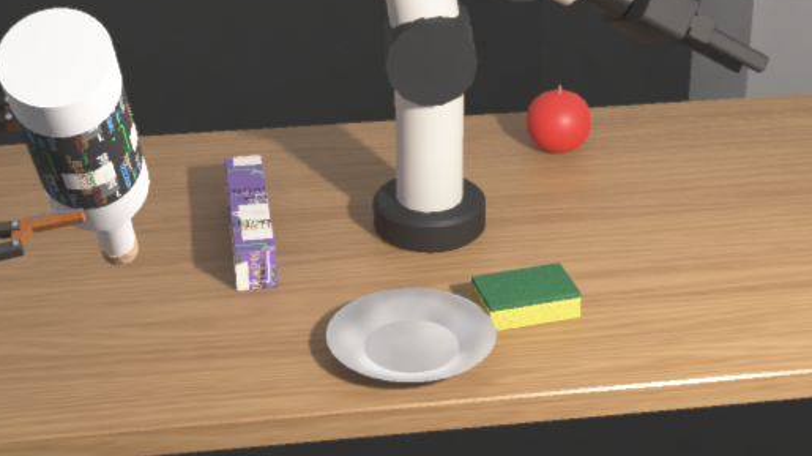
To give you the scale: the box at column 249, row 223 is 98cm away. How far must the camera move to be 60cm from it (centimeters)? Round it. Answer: Going by the figure you gave, it's 38cm.
